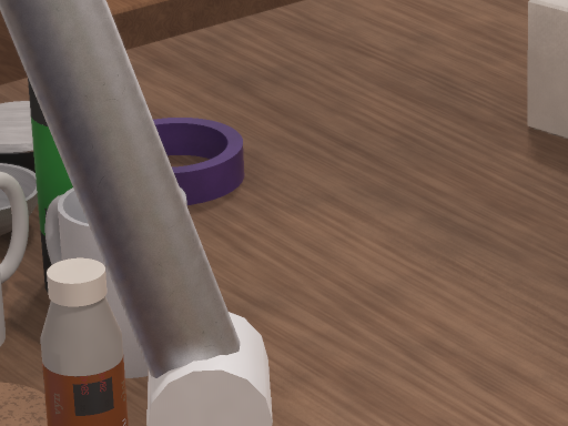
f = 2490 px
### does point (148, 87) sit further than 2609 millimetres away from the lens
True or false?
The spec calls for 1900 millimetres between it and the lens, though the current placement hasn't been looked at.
False

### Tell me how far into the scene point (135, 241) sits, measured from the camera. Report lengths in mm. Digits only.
1112

